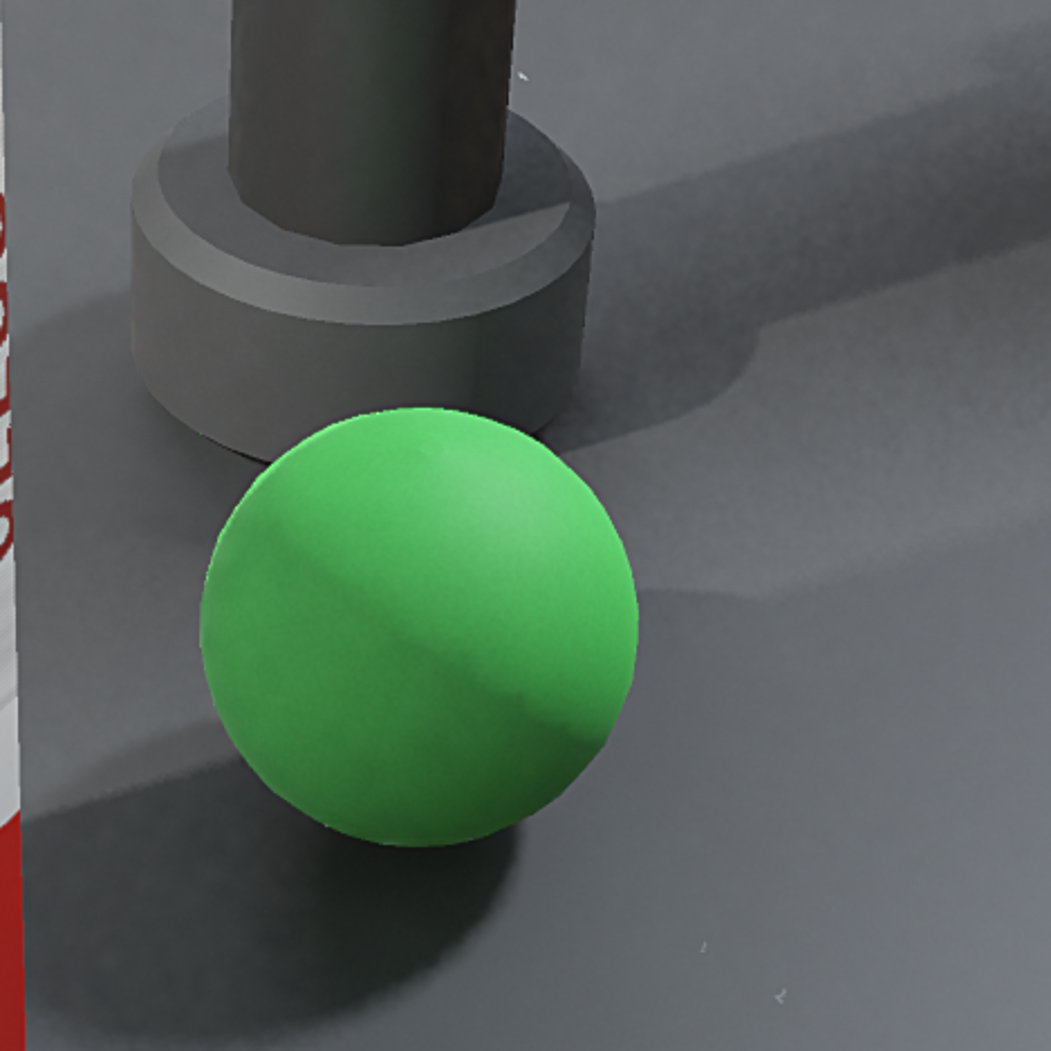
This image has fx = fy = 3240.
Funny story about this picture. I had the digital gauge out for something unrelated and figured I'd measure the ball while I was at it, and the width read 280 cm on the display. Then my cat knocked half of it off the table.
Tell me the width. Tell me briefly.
It looks closer to 5.5 cm, so I'd double-check that 280 cm.

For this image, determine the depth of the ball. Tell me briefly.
Approximately 39.2 cm.

